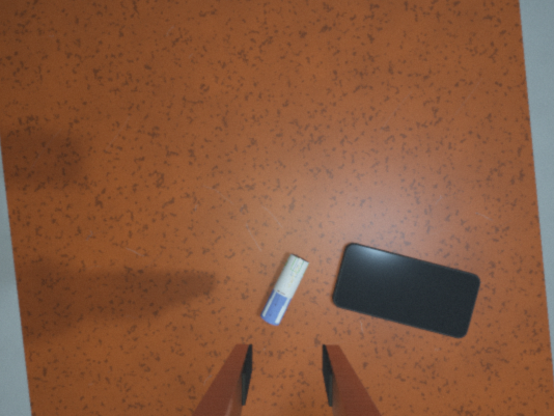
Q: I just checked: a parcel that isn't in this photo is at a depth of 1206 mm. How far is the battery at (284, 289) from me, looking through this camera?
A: 335 mm
